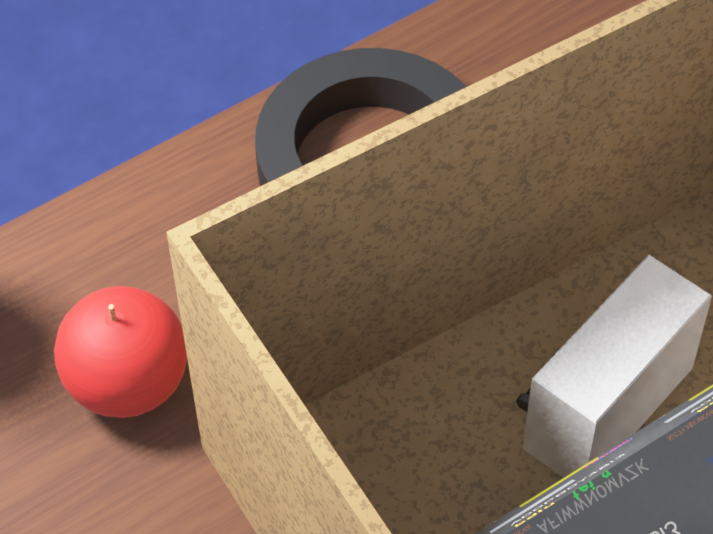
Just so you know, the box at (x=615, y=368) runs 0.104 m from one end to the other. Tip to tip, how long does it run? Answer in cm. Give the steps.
True size = 10.4 cm (from the question)
There's nothing to calculate: the length is 10.4 cm.
